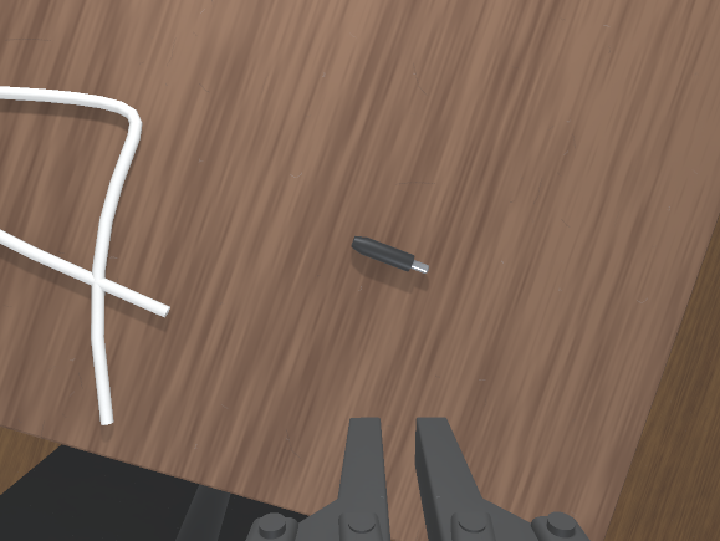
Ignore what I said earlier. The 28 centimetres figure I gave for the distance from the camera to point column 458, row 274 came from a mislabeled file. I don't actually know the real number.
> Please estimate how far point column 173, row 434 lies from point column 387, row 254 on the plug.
Around 16.5 centimetres
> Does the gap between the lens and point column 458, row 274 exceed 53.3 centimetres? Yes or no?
No
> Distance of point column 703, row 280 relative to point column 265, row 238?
Around 131.9 centimetres
